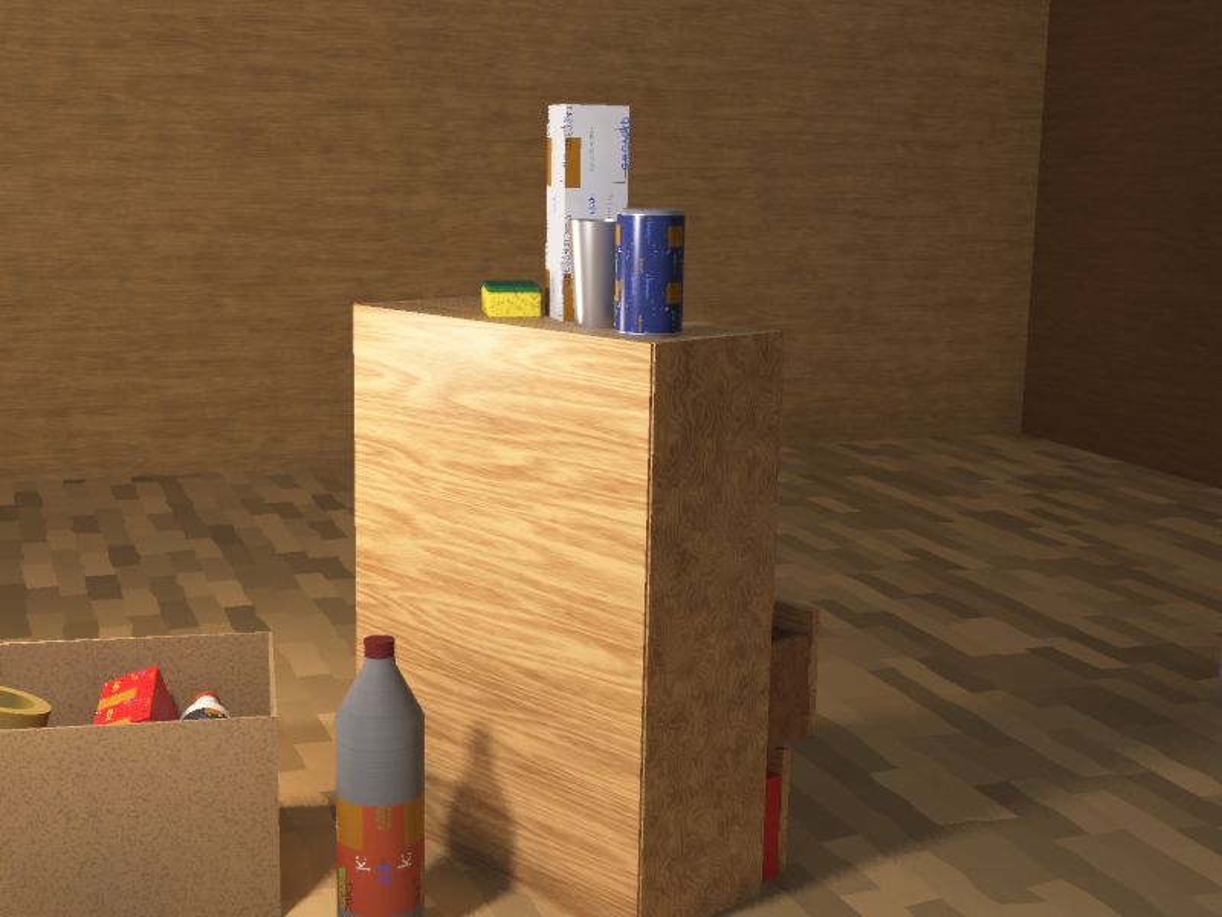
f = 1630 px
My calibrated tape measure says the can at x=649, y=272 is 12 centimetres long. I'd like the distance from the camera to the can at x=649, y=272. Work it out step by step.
Real size = 12.0 cm (as stated)
Edges: (648, 337), (651, 209)
Apparent size = √((651 - 648)² + (337 - 209)²) = 128 px
Depth = focal length × real size / apparent size = 1630 × 12.0 / 128 = 152.8 cm
